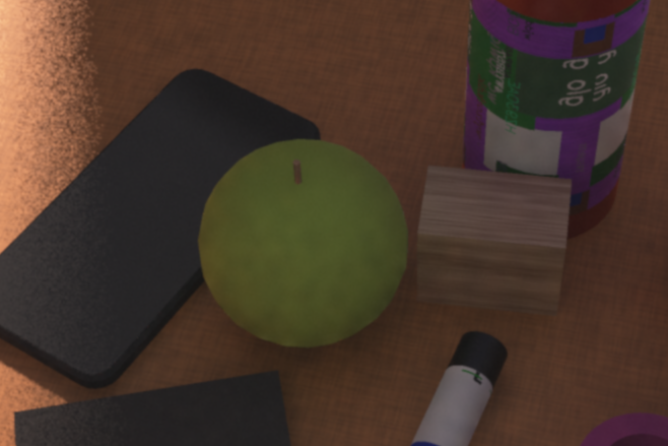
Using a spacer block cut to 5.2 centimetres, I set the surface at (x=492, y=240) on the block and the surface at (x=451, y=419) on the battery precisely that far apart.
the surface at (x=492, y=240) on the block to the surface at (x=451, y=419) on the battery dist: 5.2 centimetres.
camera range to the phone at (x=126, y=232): 47.6 centimetres.
